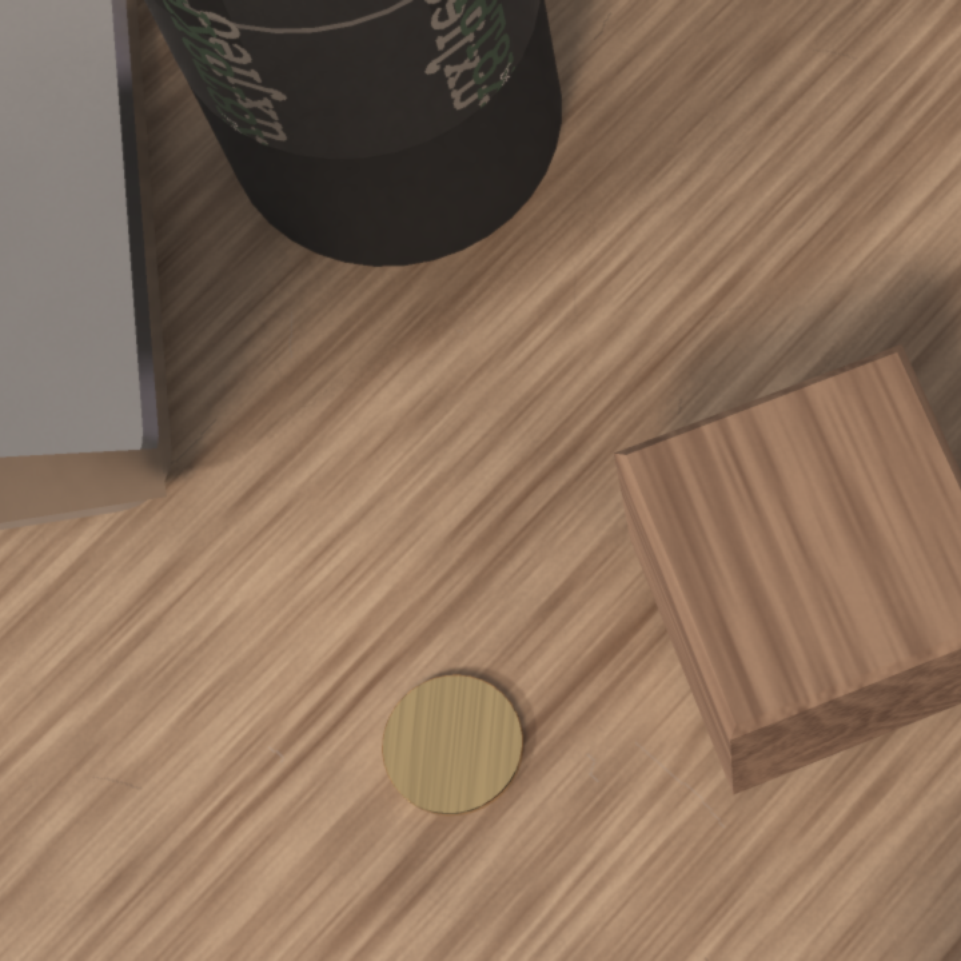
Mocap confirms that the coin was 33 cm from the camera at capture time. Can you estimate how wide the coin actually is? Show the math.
Depth ≈ 33.0 cm (given)
Edges: (382, 745), (523, 745)
Span in pixels = 523 - 382 = 141 px
Focal length ≈ 2060 px
True span = depth · span in pixels / focal length = 33.0 · 141 / 2060 = 2.3 cm
